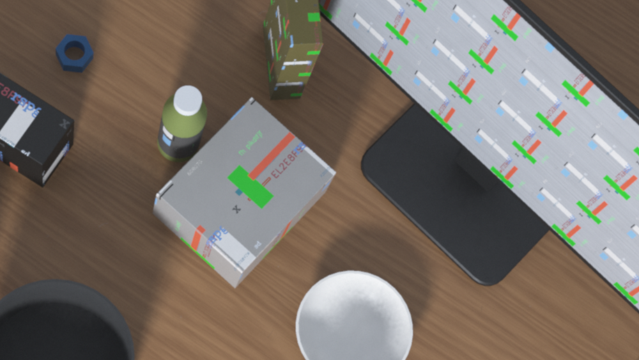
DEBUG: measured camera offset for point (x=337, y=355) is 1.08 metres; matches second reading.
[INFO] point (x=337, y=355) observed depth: 1.08 metres
